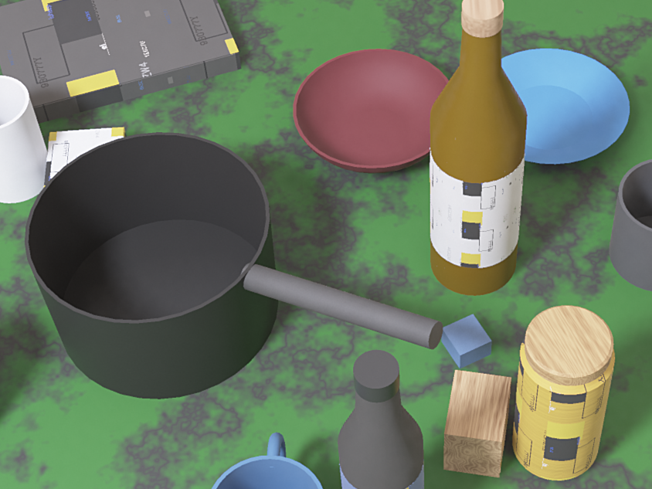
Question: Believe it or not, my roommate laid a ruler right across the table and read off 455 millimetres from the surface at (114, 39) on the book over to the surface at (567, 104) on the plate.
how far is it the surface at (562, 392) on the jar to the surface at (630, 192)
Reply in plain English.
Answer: The straight-line distance between the surface at (562, 392) on the jar and the surface at (630, 192) is 283 millimetres.

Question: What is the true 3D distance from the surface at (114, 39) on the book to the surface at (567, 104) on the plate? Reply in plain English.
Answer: The surface at (114, 39) on the book and the surface at (567, 104) on the plate are 455 millimetres apart.

